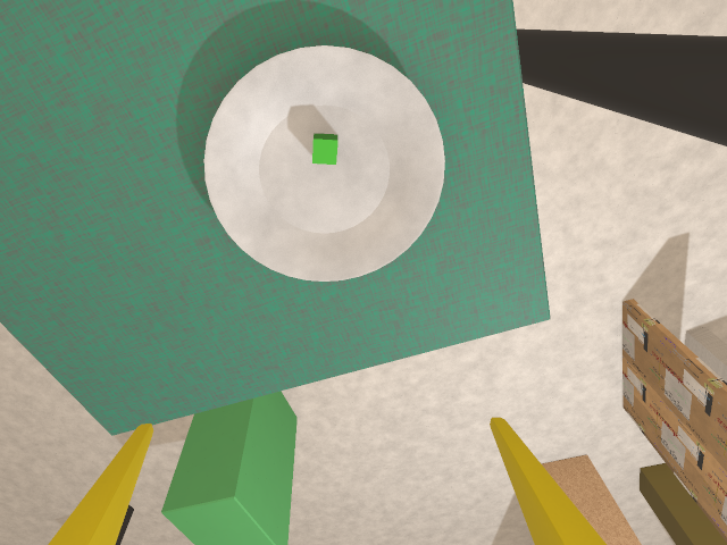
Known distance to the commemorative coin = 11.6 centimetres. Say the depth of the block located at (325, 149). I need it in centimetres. 34.1
